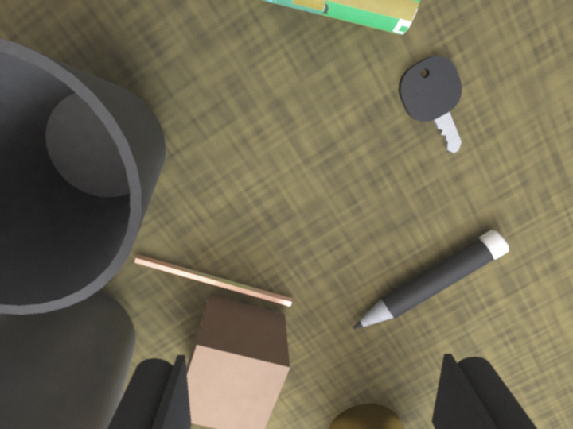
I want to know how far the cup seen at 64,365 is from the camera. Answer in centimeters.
14.7
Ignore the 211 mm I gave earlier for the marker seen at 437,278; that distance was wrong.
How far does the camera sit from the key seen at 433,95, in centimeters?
17.8
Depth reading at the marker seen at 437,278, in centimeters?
19.8
